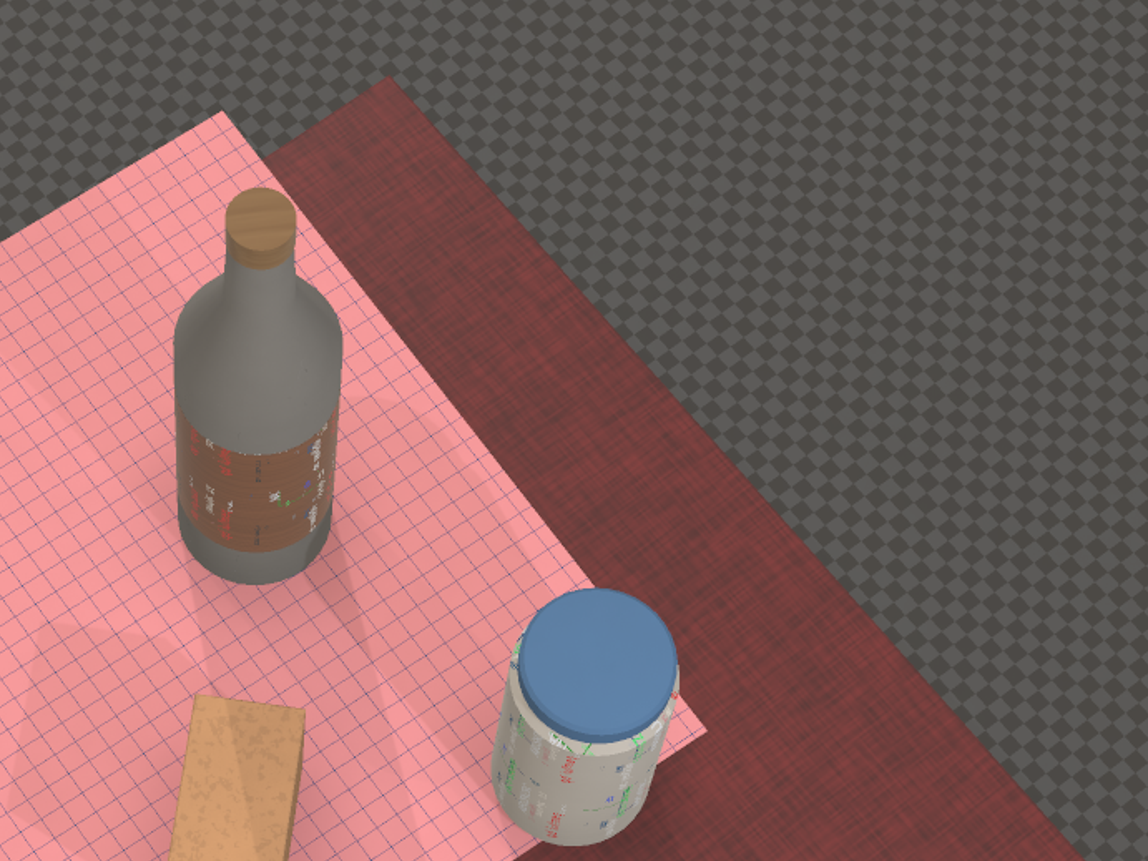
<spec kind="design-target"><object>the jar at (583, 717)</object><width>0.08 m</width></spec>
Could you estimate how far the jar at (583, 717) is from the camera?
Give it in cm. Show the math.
True size ≈ 7.3 cm
Endpoints: (503, 696), (663, 736)
Size in pixels = √((663 − 503)² + (736 − 696)²) = 165 px
Focal length ≈ 3710 px
Depth = focal length × true size / size in pixels = 3710 × 7.3 / 165 = 164.1 cm
